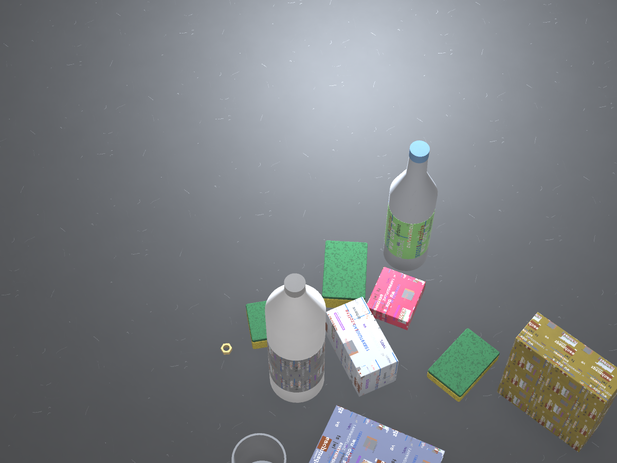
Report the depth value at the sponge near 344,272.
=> Somewhere near 187 cm.
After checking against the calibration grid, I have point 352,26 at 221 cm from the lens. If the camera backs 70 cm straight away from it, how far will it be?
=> That would be 291 cm.
